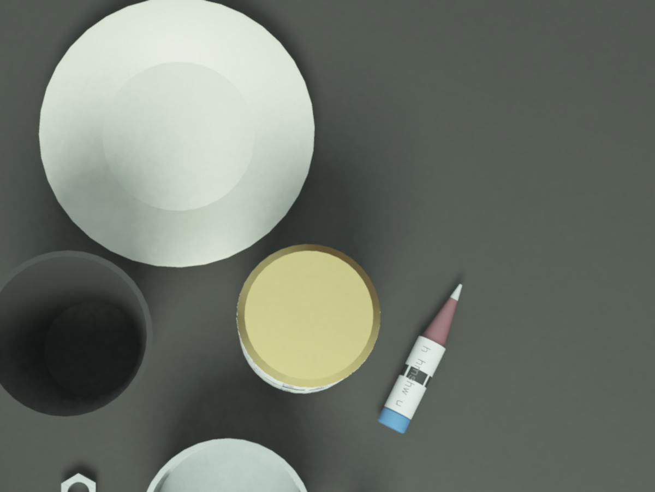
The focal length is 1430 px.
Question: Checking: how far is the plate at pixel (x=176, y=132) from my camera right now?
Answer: 84.8 cm.

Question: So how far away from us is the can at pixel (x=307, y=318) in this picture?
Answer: It's roughly 73.1 cm from the lens.

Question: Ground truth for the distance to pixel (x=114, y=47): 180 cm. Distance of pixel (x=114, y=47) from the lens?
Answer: Depth: 180 cm.

